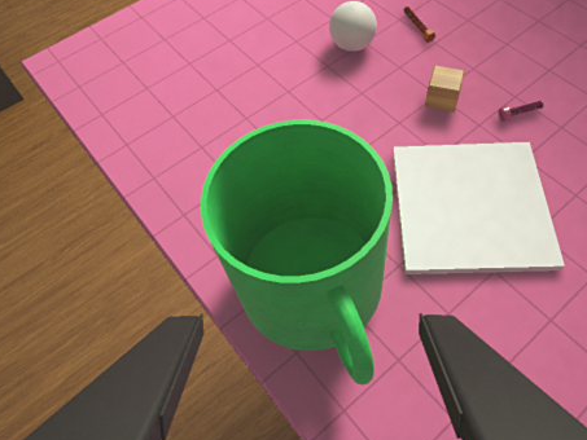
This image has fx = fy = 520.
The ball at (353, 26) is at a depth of 40.6cm.
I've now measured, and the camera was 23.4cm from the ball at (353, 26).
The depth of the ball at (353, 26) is 23.4cm.
